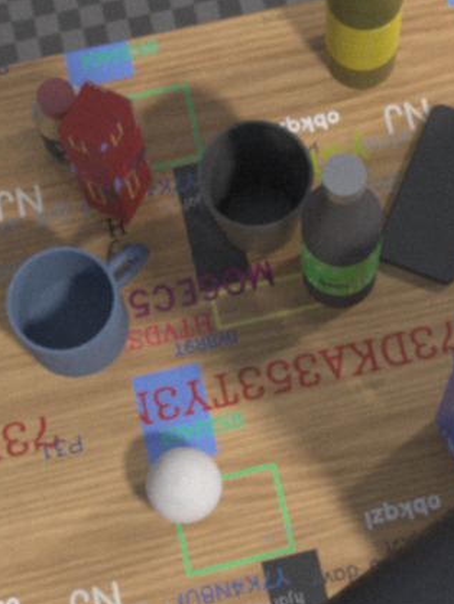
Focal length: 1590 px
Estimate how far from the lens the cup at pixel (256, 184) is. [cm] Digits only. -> 129
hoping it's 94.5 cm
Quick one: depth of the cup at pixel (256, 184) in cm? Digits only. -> 129
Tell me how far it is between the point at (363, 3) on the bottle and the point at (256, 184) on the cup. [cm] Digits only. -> 19.2
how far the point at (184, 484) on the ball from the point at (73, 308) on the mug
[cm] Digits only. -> 18.4
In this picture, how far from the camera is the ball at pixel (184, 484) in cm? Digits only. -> 117.6
